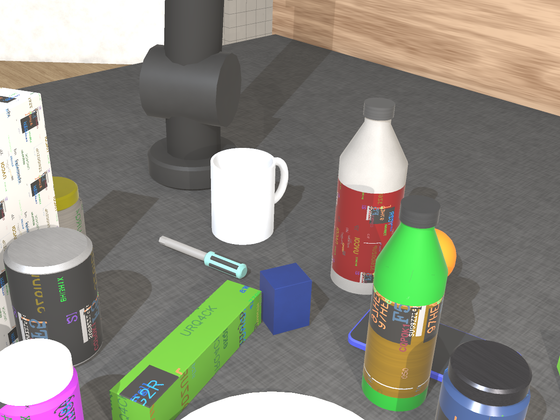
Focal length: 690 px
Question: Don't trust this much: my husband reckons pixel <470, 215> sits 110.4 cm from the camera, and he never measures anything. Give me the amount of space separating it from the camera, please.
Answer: 89.9 cm

